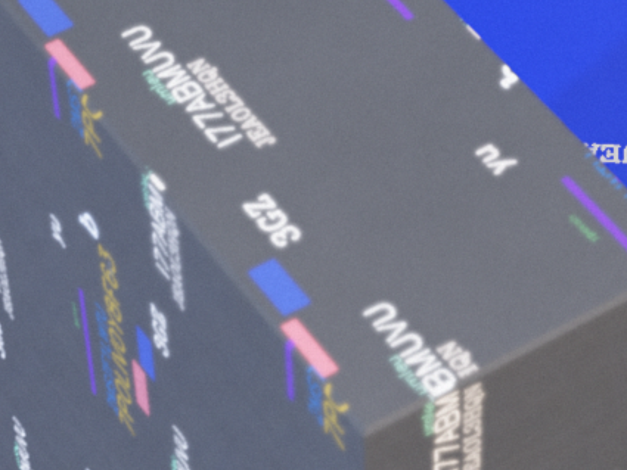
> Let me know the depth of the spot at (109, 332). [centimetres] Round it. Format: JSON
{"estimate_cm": 47}
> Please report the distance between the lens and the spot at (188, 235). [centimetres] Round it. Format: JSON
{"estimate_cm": 42}
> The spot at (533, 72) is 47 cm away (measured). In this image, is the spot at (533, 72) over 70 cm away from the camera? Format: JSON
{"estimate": false}
